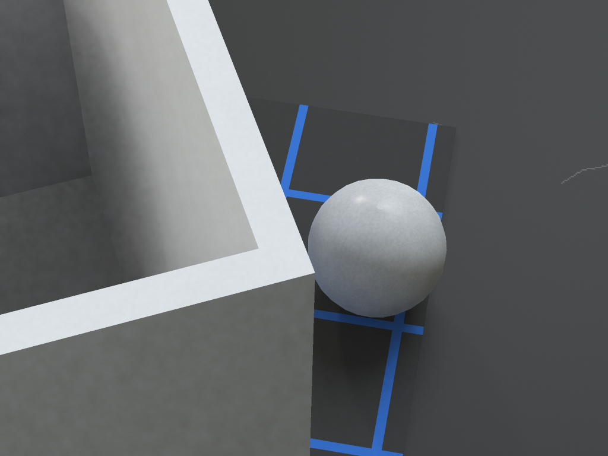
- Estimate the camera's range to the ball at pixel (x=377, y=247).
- 42.8 centimeters
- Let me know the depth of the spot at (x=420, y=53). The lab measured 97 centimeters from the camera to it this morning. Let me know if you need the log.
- 97 centimeters
